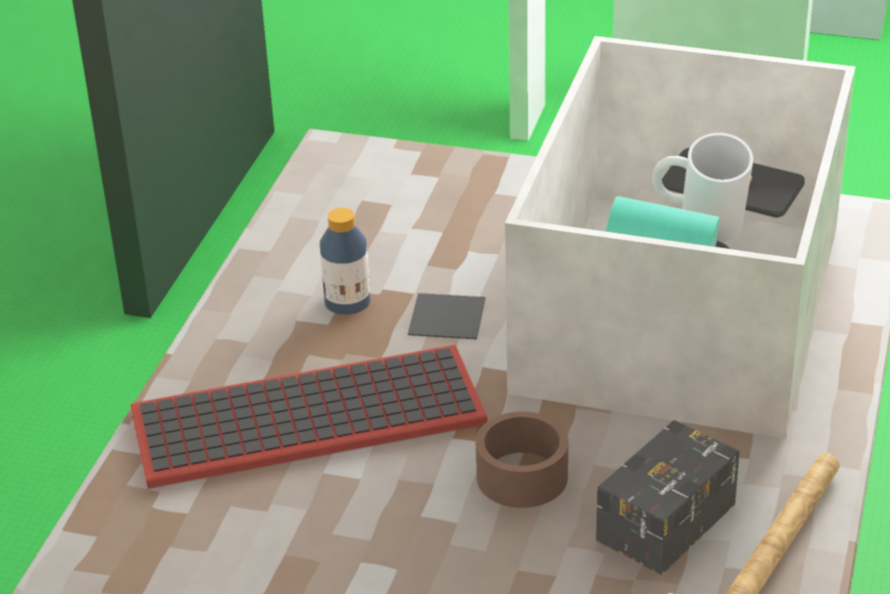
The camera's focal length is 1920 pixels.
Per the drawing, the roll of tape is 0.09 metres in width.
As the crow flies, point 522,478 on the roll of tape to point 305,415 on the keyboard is 0.26 metres.
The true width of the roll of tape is 0.09 metres.
